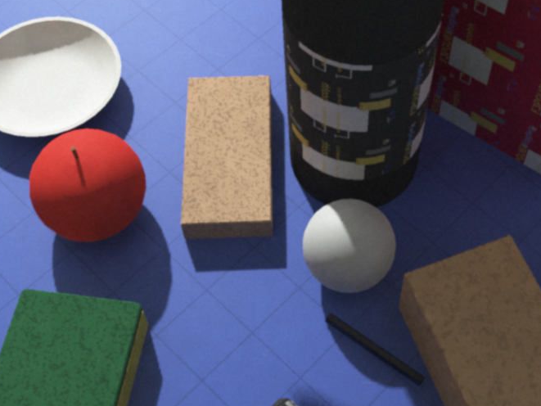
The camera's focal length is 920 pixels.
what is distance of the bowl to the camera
The camera is 25.8 inches from the bowl.
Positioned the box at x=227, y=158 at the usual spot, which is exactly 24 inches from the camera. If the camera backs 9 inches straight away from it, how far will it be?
That comes to 33 inches.
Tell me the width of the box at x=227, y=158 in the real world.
2.3 inches wide.
